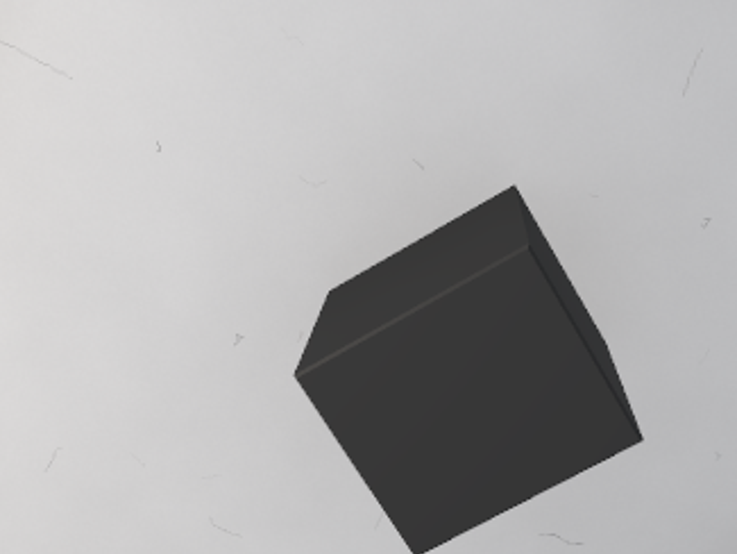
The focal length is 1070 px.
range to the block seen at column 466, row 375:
17 centimetres
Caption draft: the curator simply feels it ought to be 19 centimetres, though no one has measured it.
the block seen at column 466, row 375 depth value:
17 centimetres
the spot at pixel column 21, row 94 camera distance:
21 centimetres
